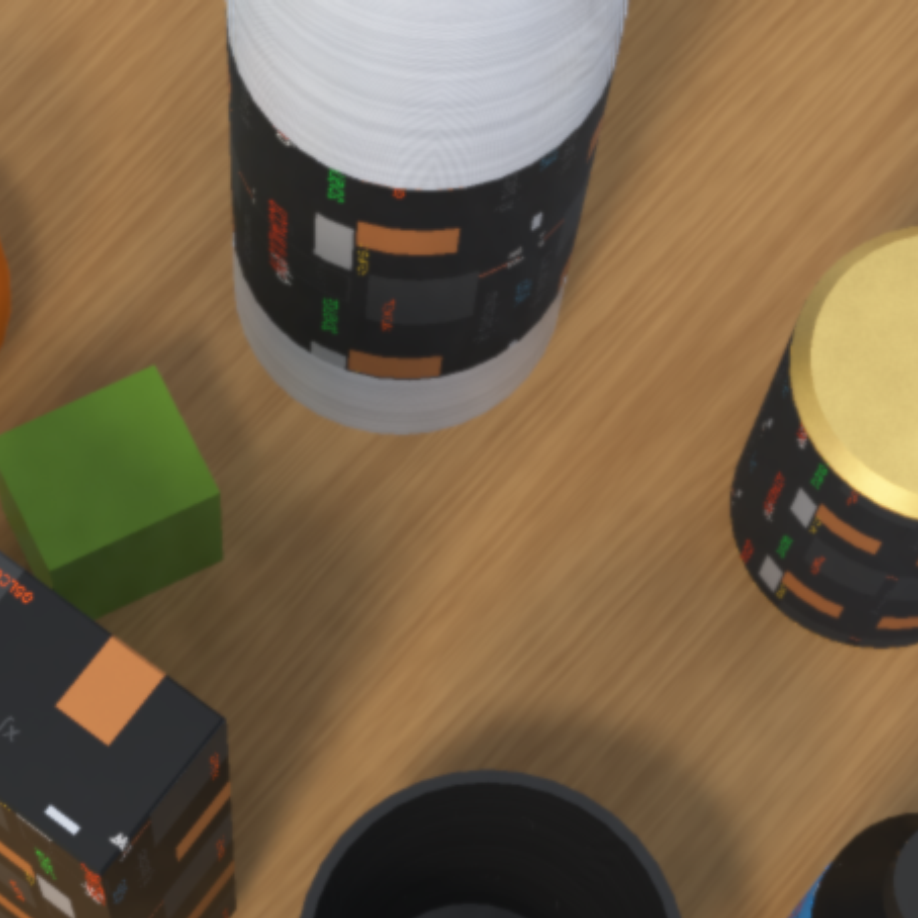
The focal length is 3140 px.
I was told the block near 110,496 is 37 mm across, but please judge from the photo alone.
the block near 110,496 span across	51 mm.
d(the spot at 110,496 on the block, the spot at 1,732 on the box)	163 mm.
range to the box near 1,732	610 mm.
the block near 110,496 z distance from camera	766 mm.
